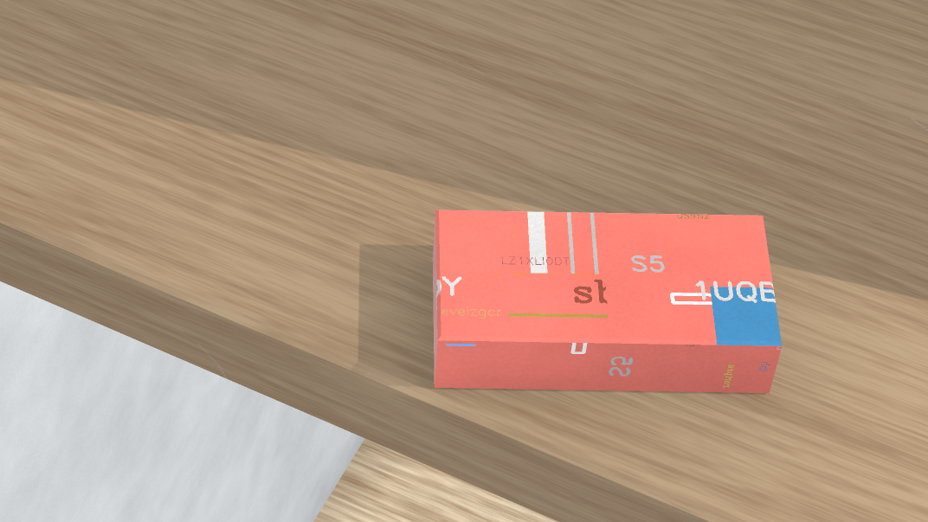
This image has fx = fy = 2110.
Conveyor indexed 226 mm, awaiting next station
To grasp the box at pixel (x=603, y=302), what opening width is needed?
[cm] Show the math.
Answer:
Depth ≈ 51.0 cm
Edge pixels: (605, 389), (608, 213)
Size in pixels = √((608 − 605)² + (389 − 213)²) = 176 px
Real size = depth × size in pixels / focal length = 51.0 × 176 / 2110 = 4.3 cm
